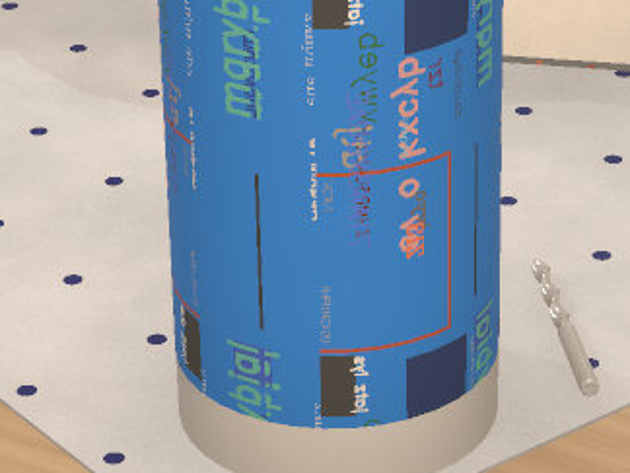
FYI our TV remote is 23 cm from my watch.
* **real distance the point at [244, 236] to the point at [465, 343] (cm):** 5.2
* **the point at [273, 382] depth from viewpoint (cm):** 59.3
